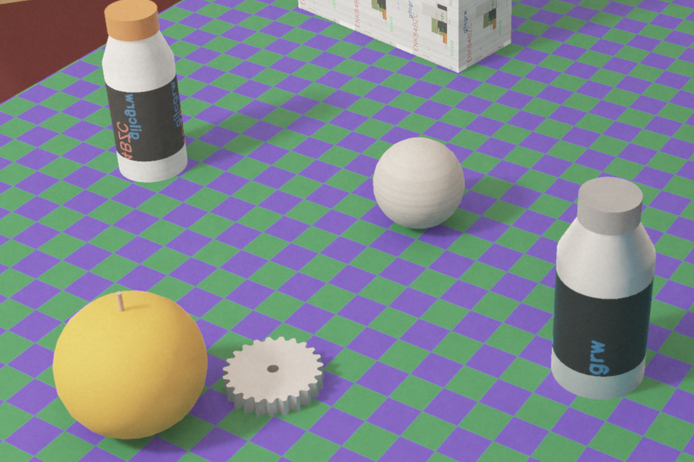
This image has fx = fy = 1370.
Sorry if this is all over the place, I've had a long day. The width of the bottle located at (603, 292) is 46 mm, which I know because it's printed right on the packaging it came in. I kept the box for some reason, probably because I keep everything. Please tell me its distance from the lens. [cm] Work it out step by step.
Real size ≈ 4.6 cm (your figure)
Edges: (555, 284), (651, 291)
Size in pixels = √((651 - 555)² + (291 - 284)²) = 96 px
Distance from the camera = focal length · real size / size in pixels = 1370 · 4.6 / 96 = 65.6 cm
